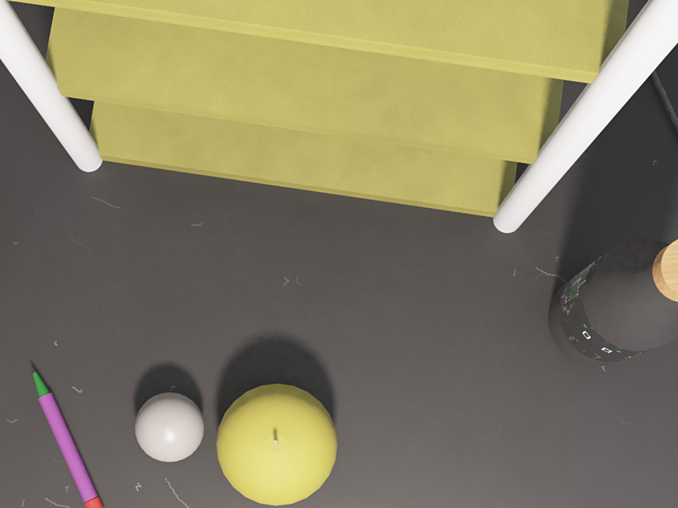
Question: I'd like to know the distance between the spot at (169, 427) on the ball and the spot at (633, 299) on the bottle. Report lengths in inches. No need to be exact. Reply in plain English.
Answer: As the crow flies, the spot at (169, 427) on the ball to the spot at (633, 299) on the bottle is 11 inches.

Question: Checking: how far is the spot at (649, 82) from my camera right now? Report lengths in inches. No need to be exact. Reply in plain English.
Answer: The distance from the camera to the spot at (649, 82) is 37 inches.

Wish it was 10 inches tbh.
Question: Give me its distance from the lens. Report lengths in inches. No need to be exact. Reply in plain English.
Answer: The distance from the camera to the spot at (649, 82) is 37 inches.

